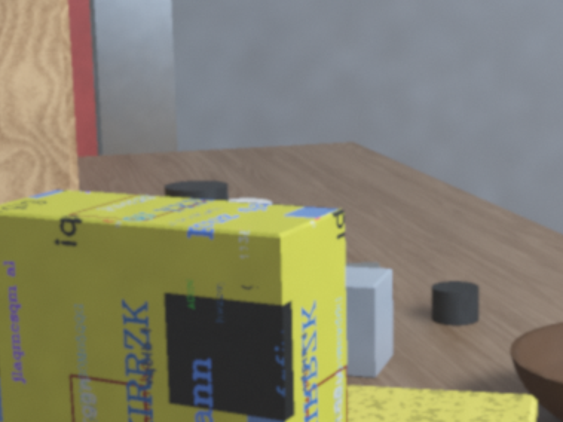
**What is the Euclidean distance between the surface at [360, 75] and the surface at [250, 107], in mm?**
382 millimeters.

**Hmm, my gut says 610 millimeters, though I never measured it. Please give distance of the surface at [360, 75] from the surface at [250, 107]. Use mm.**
382 millimeters.

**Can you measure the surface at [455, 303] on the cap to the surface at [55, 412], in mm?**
501 millimeters.

